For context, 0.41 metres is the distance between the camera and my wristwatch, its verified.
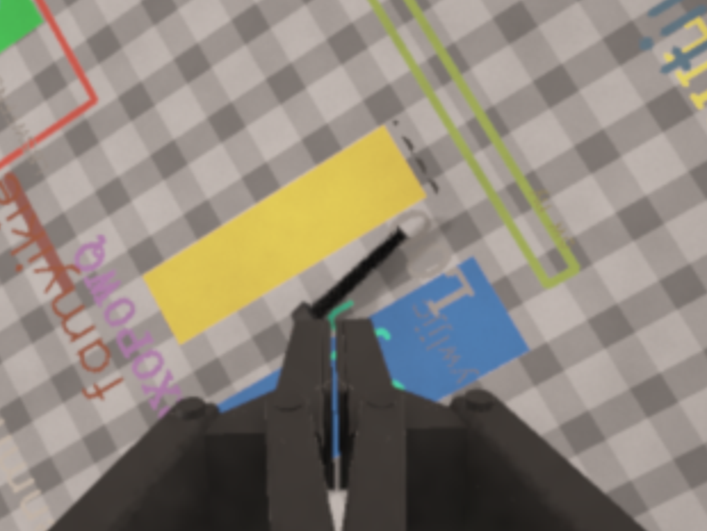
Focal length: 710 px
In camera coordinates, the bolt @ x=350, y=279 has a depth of 0.22 metres.
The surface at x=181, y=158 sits 0.24 metres from the camera.
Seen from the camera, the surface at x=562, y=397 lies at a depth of 0.22 metres.
